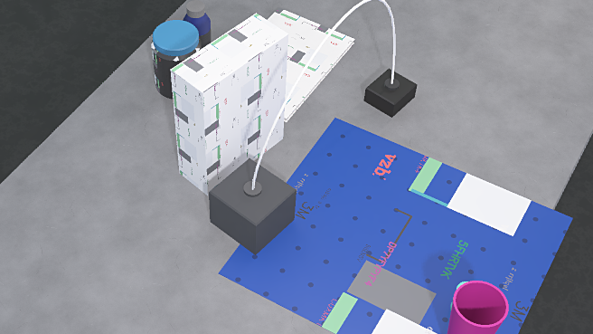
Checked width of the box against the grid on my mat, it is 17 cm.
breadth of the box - 17 cm.
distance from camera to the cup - 97 cm.
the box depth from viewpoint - 105 cm.
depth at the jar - 117 cm.
